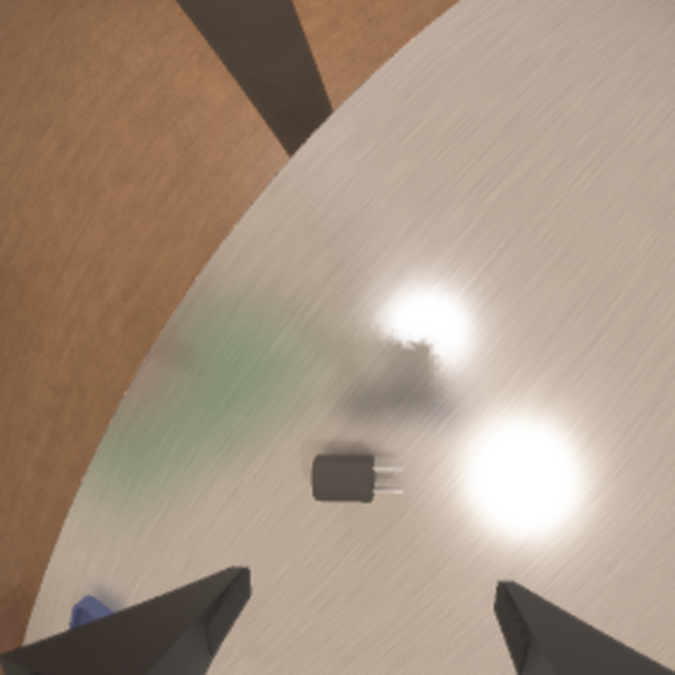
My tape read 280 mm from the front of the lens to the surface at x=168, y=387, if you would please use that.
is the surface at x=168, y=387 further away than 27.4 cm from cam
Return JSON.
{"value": true}

